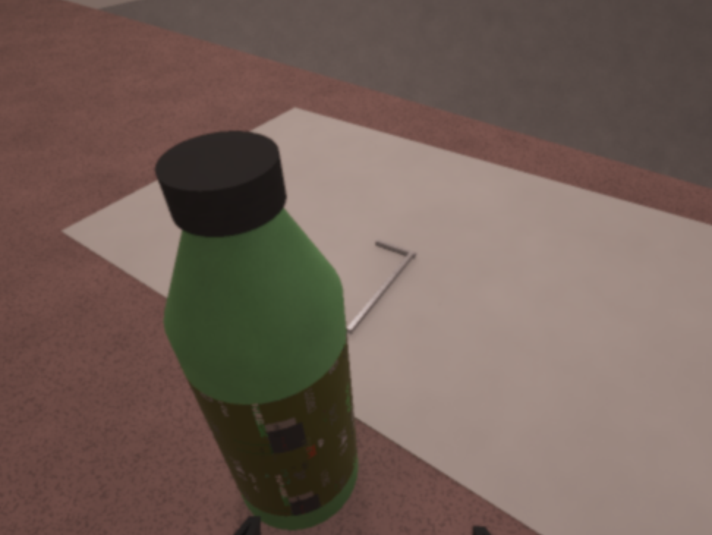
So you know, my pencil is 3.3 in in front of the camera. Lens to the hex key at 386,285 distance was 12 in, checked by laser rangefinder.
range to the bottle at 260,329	5 in
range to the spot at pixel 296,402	5.7 in
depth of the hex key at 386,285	12 in
